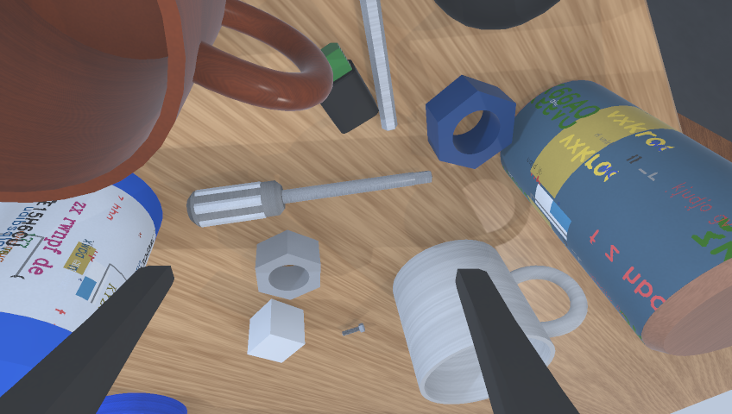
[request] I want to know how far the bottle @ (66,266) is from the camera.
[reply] Around 13.4 cm
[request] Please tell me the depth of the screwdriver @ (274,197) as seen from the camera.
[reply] Around 18.7 cm
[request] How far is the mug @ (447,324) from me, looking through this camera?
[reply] Around 21.8 cm
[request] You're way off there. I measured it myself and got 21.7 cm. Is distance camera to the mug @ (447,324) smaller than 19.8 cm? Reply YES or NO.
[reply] NO
